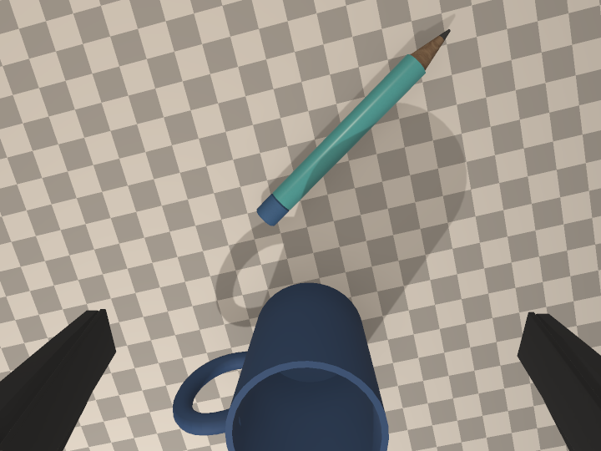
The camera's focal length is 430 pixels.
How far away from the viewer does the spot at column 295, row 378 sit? 28.5 cm
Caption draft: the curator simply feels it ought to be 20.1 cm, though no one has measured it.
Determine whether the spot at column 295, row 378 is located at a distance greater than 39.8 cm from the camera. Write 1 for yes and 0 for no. 0
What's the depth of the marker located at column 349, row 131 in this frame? 24.3 cm
